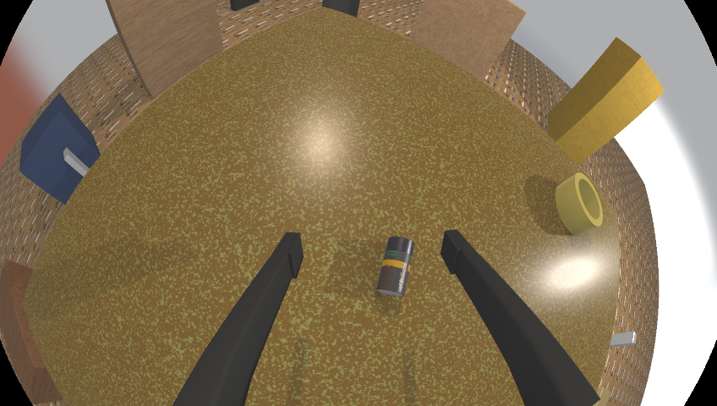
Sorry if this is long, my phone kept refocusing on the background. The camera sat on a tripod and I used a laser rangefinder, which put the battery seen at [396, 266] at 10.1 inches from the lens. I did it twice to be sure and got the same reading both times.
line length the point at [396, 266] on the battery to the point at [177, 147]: 14.7 inches
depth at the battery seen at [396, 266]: 10.1 inches
